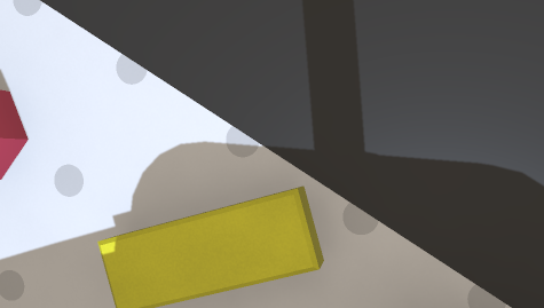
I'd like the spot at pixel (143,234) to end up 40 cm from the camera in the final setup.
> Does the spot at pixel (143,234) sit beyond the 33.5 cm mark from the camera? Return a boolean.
False
